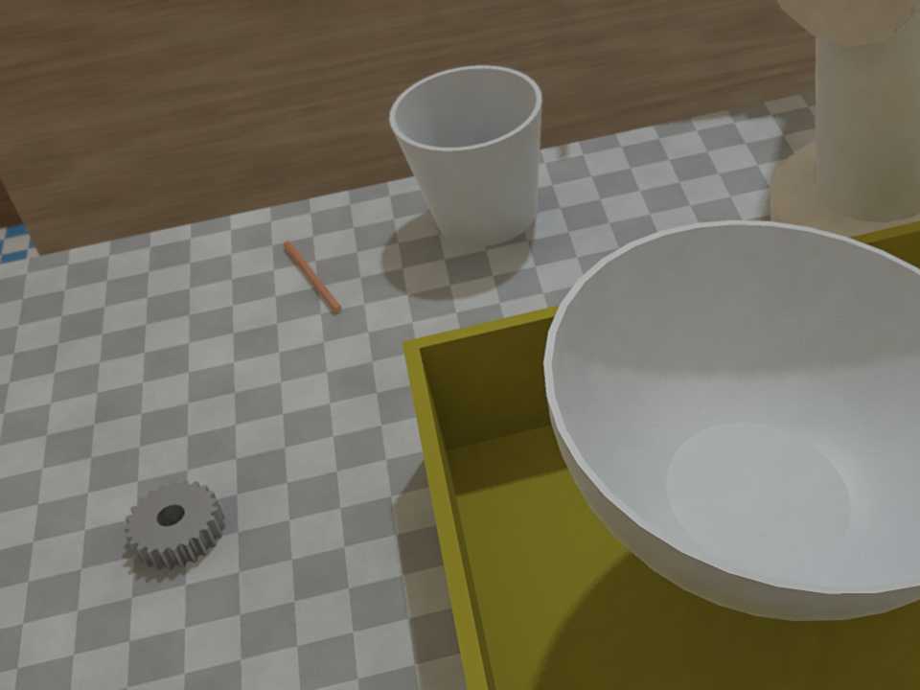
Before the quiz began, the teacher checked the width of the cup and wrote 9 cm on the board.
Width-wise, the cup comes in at 9 cm.
